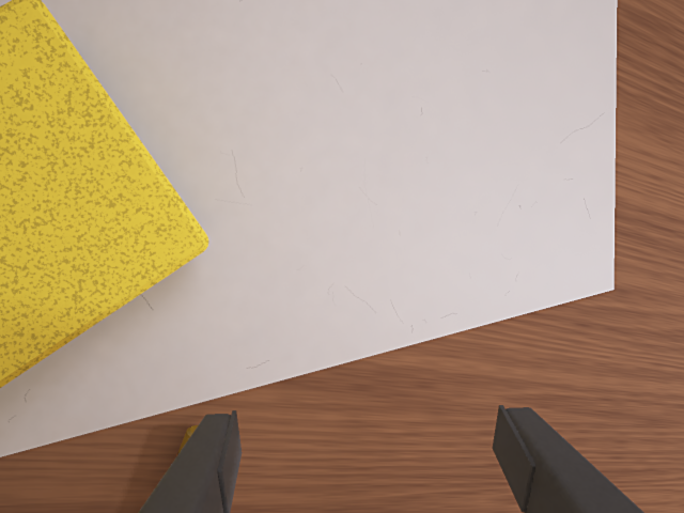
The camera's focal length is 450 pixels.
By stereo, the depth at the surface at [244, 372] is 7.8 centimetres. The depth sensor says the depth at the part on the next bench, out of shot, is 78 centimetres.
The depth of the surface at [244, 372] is 7.8 centimetres.
